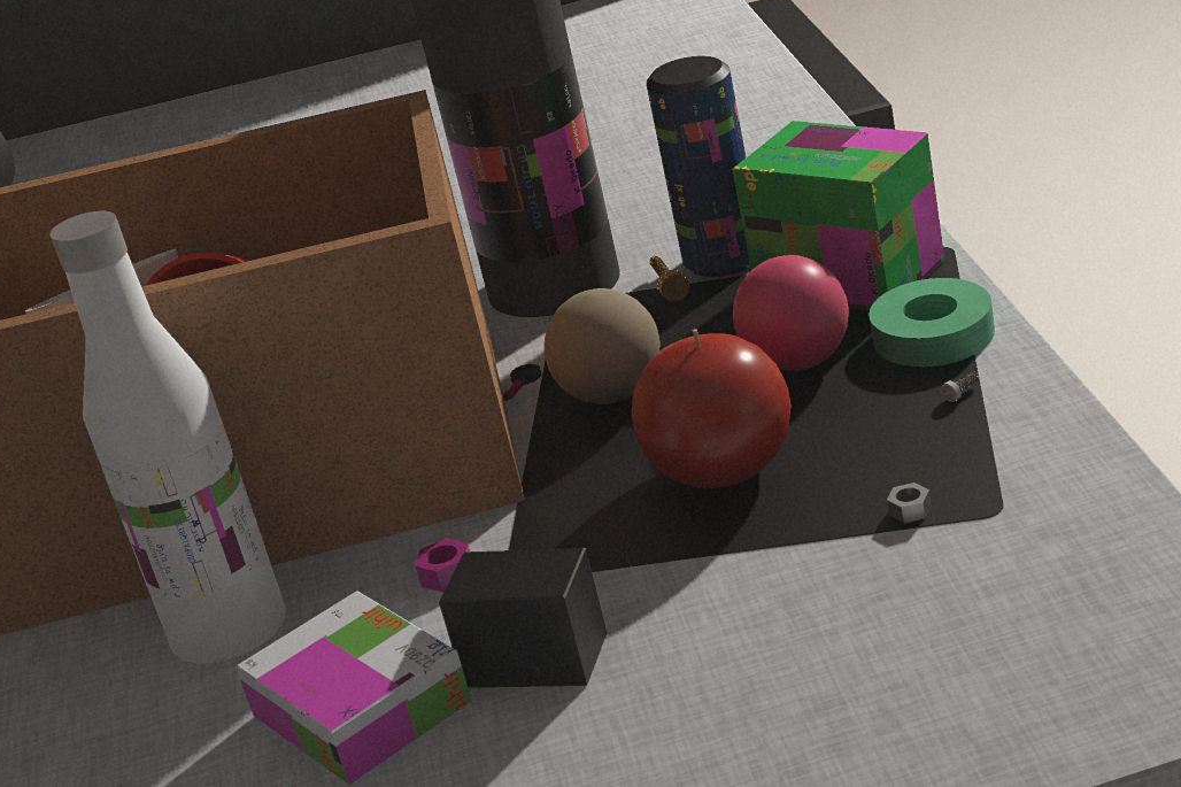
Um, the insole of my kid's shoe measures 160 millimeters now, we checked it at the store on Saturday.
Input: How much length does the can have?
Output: 141 millimeters
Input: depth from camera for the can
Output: 1242 millimeters
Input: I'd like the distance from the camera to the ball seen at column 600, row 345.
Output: 1123 millimeters
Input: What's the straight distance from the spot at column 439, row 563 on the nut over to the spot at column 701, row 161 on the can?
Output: 329 millimeters
